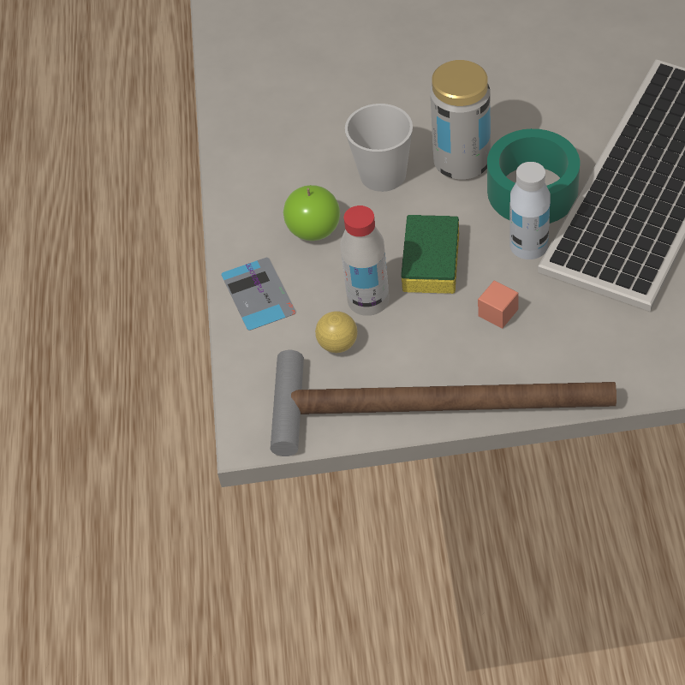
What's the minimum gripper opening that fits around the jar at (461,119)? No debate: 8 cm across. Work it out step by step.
Real span: about 8.0 cm (given)
Answer: 8.0 cm
